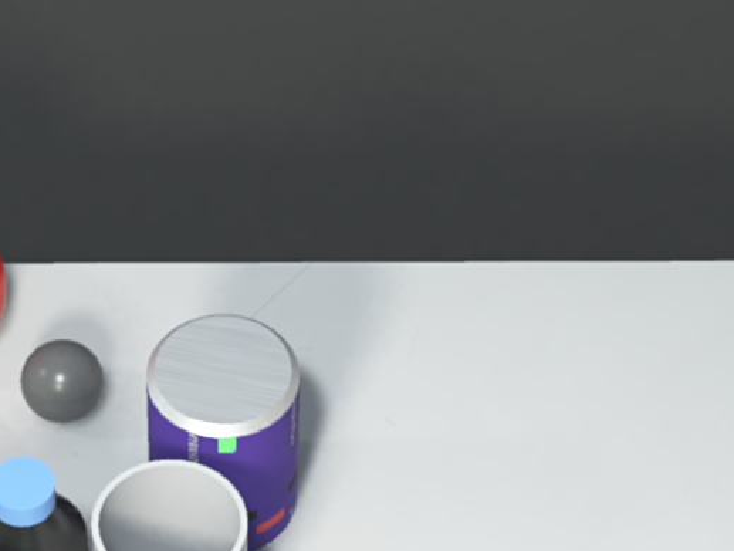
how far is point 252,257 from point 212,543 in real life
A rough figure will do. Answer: I'd say 2 ft.
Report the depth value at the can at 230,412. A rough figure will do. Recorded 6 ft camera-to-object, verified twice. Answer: Depth: 6 ft.
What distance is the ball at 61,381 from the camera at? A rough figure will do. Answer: 6 ft.
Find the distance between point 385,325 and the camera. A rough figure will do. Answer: It's 7 ft away.
